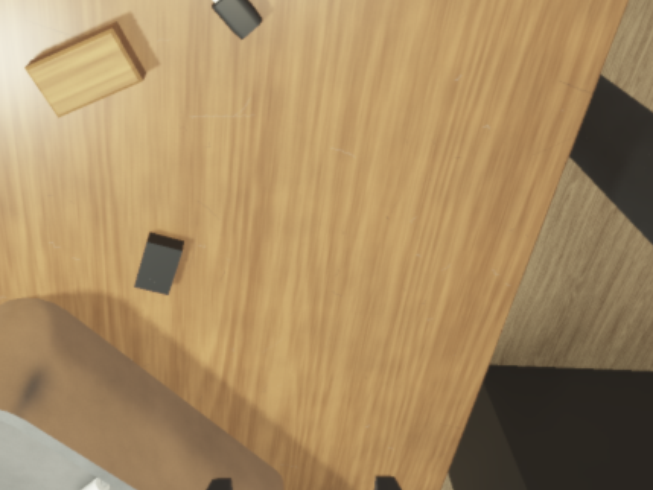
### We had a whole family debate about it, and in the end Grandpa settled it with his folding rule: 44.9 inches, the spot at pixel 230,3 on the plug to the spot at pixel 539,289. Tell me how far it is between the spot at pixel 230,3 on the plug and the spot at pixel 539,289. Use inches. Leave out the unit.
44.9

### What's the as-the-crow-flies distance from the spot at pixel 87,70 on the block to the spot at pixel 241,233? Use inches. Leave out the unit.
4.6

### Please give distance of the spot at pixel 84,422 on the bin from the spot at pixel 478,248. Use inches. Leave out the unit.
9.5

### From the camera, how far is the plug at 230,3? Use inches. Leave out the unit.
10.9

